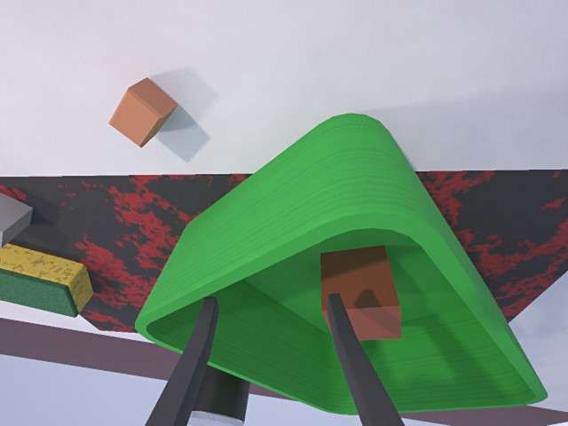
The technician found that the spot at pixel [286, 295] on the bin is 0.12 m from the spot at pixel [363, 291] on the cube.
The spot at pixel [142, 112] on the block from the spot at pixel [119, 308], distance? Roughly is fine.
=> I get 0.34 m.
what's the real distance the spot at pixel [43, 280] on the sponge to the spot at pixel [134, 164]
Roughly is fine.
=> Straight line: 0.19 m.
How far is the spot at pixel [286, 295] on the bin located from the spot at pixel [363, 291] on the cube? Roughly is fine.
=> It's 0.12 m, as stated.
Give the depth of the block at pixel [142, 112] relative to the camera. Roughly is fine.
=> The camera is 0.14 m from the block at pixel [142, 112].
